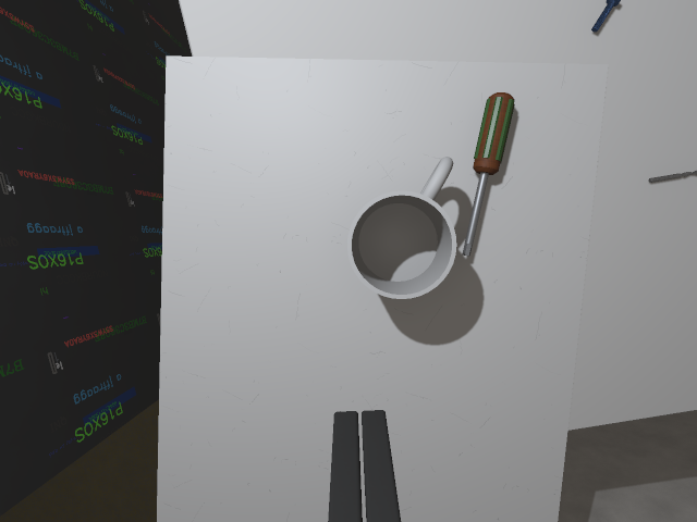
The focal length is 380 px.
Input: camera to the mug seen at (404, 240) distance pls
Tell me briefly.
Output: It's about 13 inches away.
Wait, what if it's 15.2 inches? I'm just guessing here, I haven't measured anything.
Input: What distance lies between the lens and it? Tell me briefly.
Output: It's 13 inches away.
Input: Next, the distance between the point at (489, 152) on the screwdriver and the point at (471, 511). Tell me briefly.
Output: The distance is about 12.5 inches.
